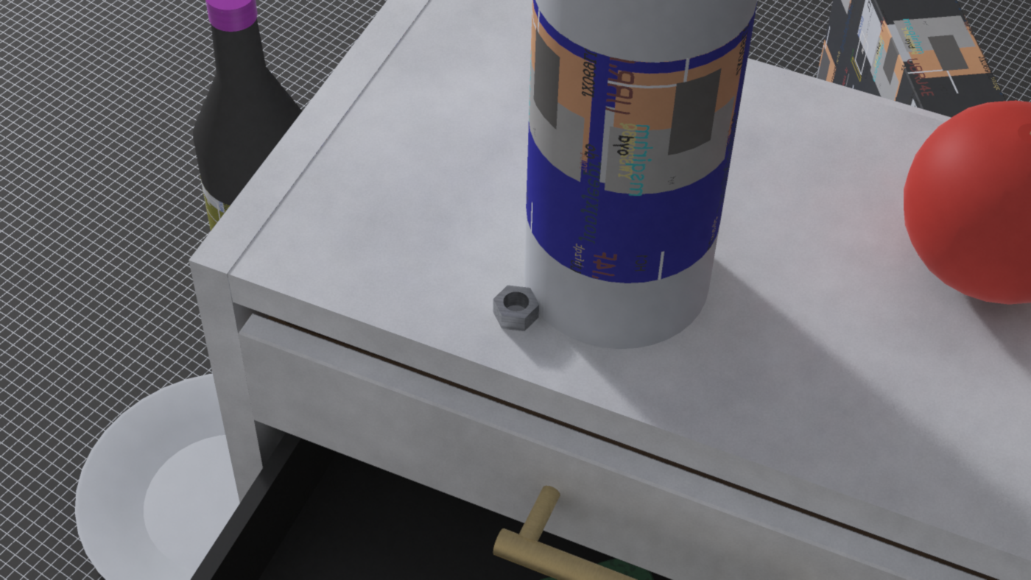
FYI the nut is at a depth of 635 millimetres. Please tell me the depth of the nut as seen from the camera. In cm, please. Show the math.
Depth = 63.5 cm (as stated)
There's nothing to calculate: the depth is 63.5 cm.
